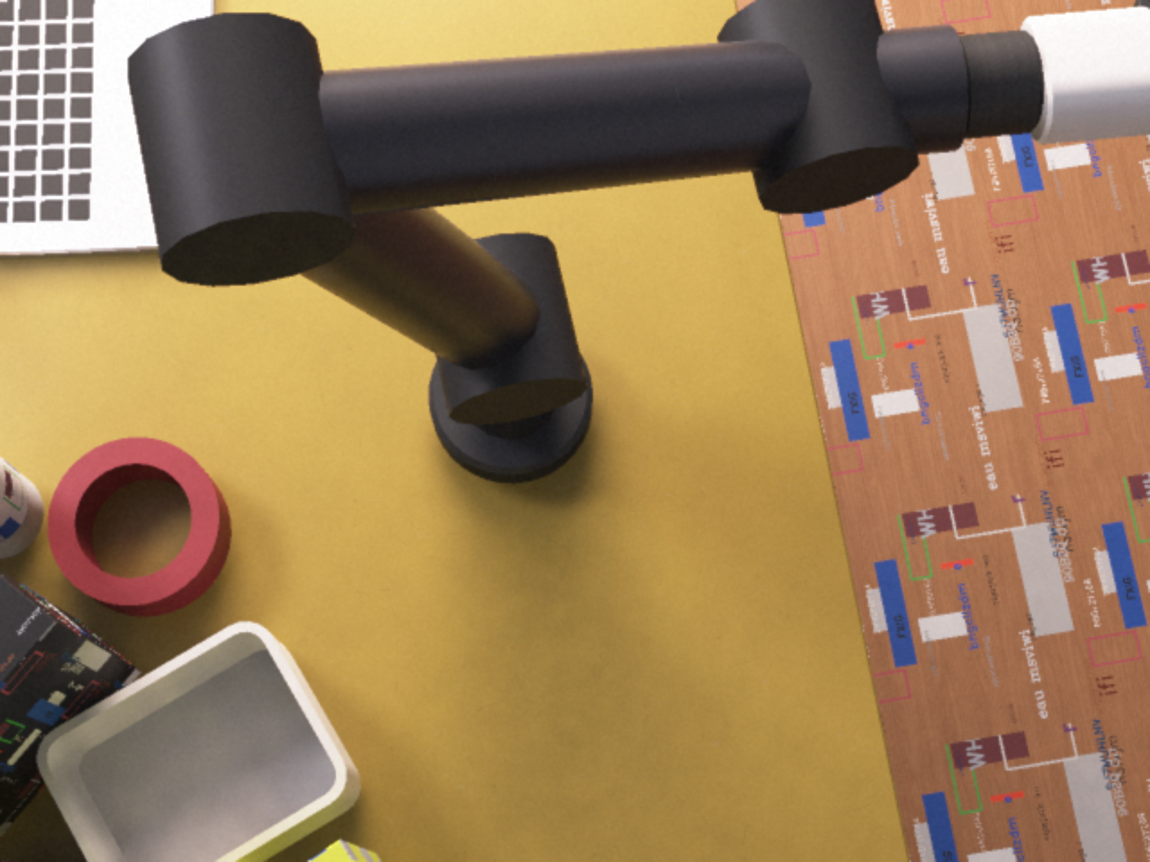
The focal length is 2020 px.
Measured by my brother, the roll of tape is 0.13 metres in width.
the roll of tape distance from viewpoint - 1.46 metres
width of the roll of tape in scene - 0.13 metres
